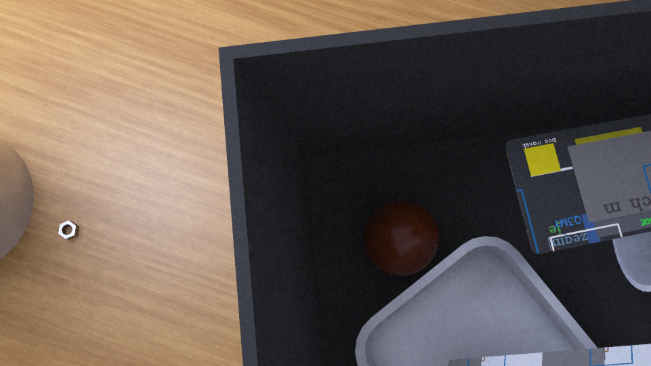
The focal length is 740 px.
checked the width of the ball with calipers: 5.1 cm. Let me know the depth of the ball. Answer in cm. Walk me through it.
Actual size: about 5.1 cm (from the question)
Opposite edges: (364, 238), (438, 238)
Apparent size = 438 - 364 = 74 px
Distance = focal length * actual size / apparent size = 740 * 5.1 / 74 = 51.0 cm
